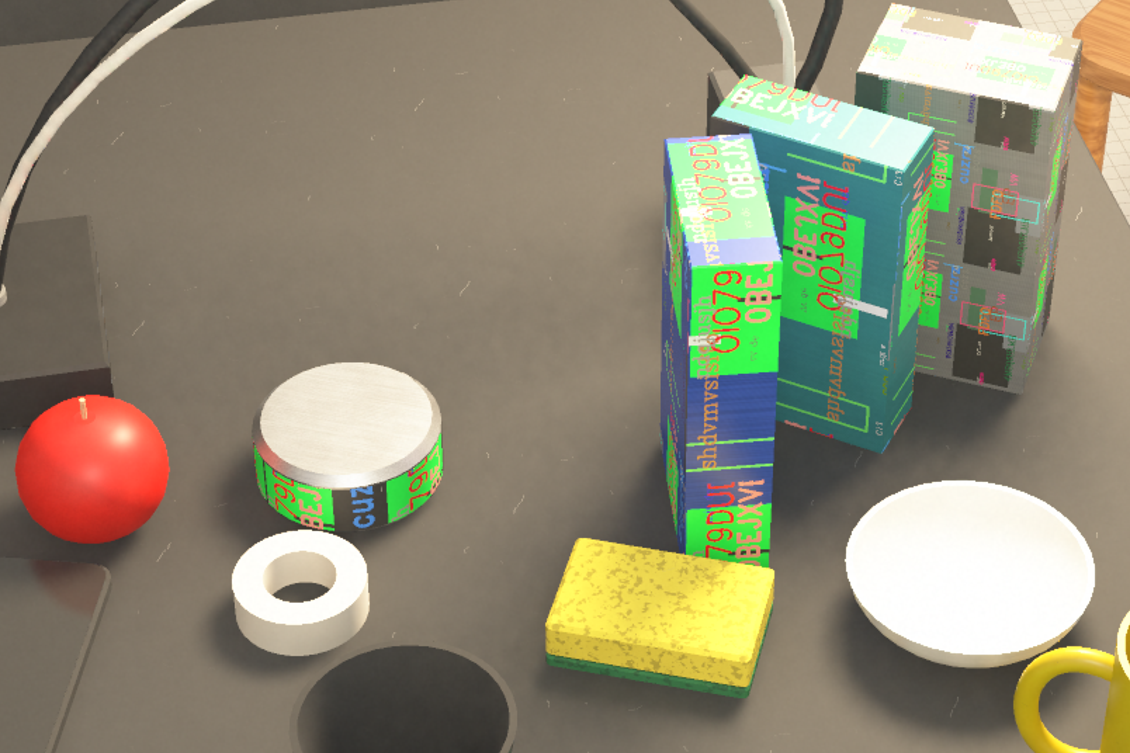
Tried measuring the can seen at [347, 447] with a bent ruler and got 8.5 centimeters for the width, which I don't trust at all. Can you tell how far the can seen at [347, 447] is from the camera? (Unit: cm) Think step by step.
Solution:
Actual size ~ 8.3 cm
Edges: (254, 452), (442, 442)
Size in the image = sqrt((442 - 254)**2 + (452 - 442)**2) = 188 px
Focal length ~ 2940 px
Distance from the camera = focal length * actual size / size in the image = 2940 * 8.3 / 188 = 129.8 cm
